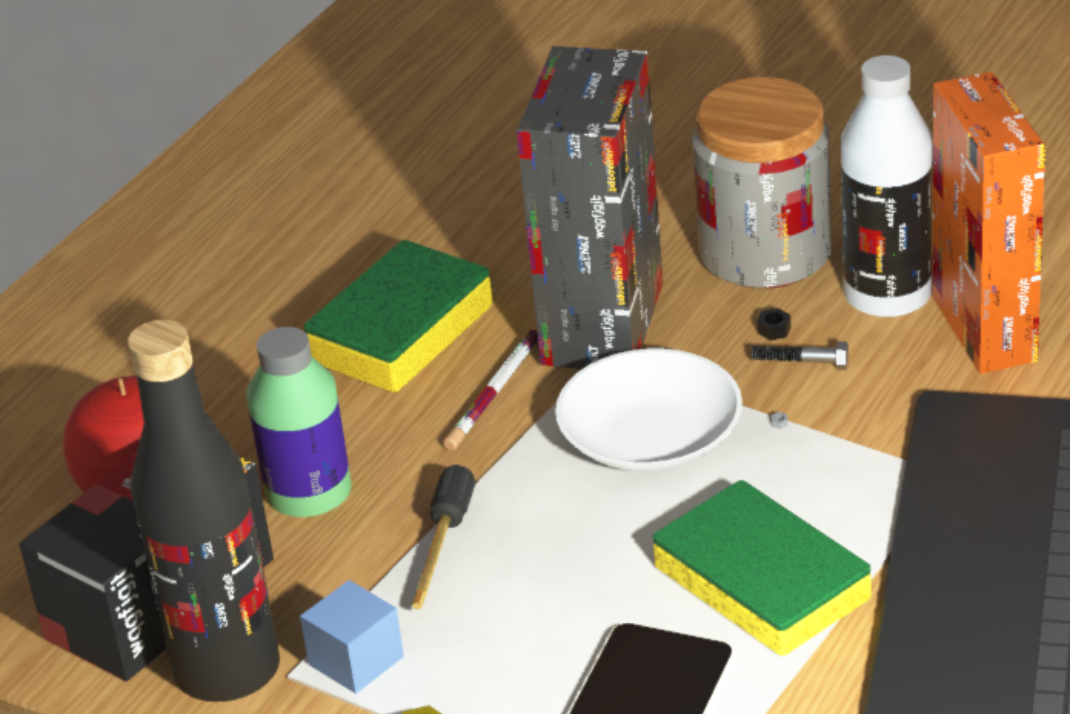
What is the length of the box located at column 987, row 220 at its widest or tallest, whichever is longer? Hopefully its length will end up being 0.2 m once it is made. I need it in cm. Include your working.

Distance ≈ 177.5 cm
Endpoints: (986, 371), (989, 73)
Size in the image = √((989 − 986)² + (371 − 73)²) = 298 px
Focal length ≈ 2870 px
Actual size = distance × size in the image ÷ focal length = 177.5 × 298 ÷ 2870 = 18.4 cm
